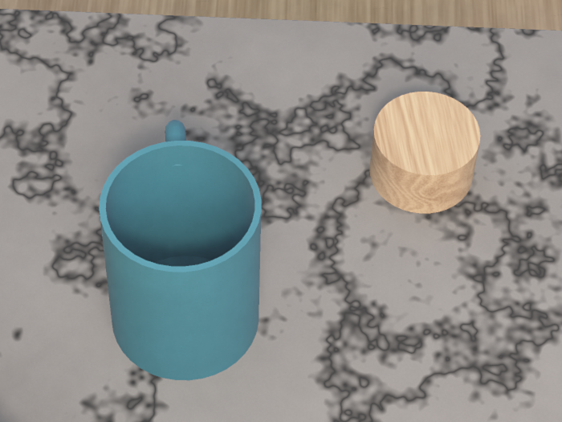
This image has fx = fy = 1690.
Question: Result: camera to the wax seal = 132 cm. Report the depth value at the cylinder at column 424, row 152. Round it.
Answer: 87 cm.

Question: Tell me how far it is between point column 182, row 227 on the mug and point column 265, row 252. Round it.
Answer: 5 cm.

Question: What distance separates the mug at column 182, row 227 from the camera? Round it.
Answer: 85 cm.

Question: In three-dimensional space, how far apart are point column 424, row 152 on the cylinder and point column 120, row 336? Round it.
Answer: 18 cm.

